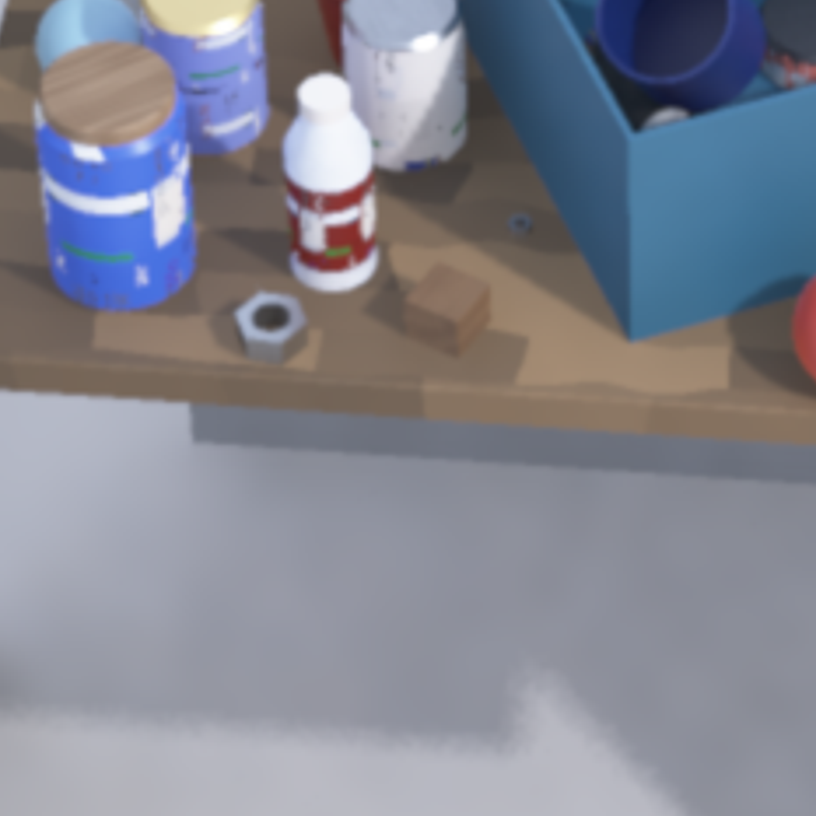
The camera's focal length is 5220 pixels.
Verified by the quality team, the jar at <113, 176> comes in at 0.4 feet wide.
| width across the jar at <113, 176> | 0.4 feet |
